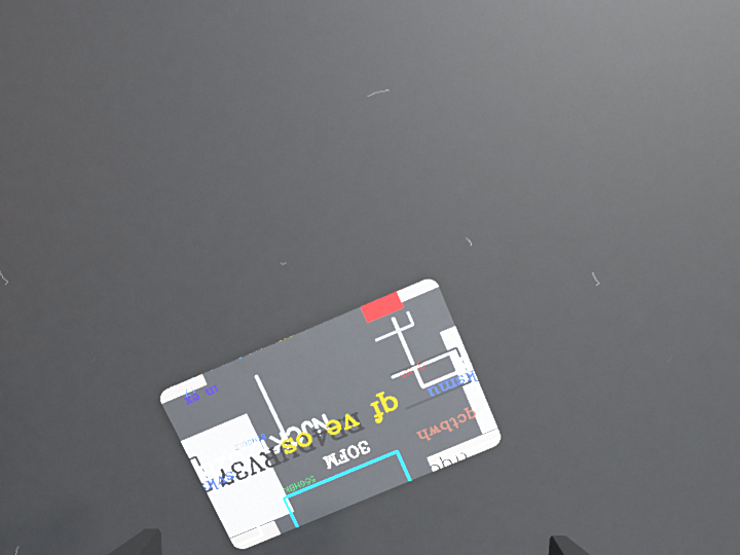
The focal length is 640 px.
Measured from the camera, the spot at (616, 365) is 18.5 centimeters away.
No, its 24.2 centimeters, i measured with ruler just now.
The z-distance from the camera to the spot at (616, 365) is 24.2 centimeters.
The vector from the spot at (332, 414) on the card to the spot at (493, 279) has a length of 7.9 centimeters.
